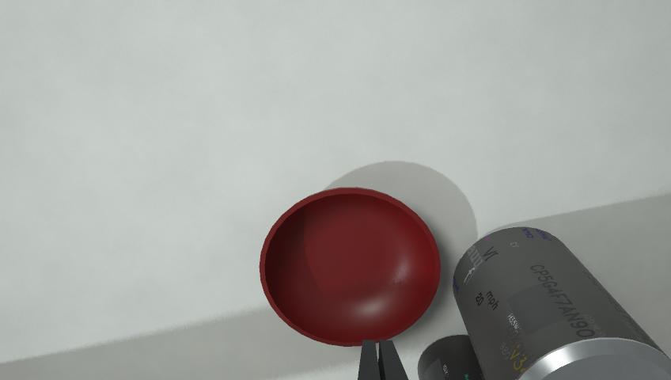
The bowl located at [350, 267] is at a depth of 11.5 inches.
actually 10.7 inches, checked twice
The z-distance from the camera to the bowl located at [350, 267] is 10.7 inches.
